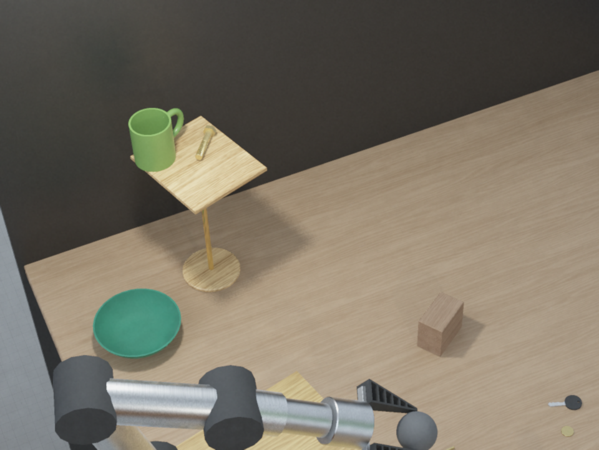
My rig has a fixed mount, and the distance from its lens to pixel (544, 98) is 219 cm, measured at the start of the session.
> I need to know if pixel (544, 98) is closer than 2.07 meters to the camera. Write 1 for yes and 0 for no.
0
